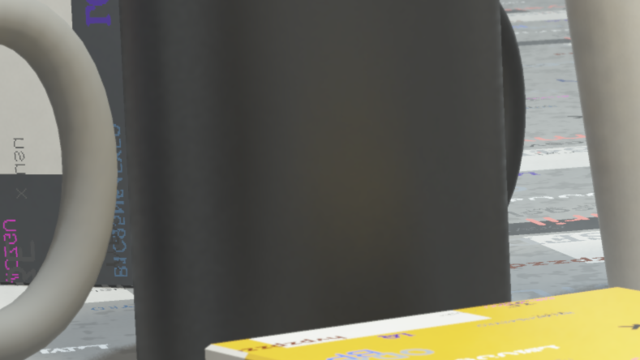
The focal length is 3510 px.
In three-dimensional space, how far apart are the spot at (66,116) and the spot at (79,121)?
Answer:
Approximately 0.1 inches
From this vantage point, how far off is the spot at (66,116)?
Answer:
Approximately 24.5 inches
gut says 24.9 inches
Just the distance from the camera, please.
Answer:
Approximately 24.5 inches
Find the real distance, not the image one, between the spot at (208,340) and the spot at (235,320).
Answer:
Approximately 0.3 inches
